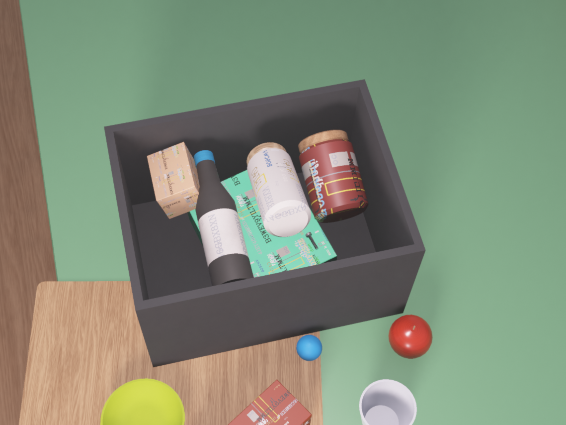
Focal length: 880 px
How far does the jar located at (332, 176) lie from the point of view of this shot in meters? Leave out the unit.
1.29
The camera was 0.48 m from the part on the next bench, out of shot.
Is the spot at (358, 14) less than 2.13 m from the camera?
Yep.
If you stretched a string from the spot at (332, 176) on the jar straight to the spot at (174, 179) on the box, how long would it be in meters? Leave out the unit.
0.23
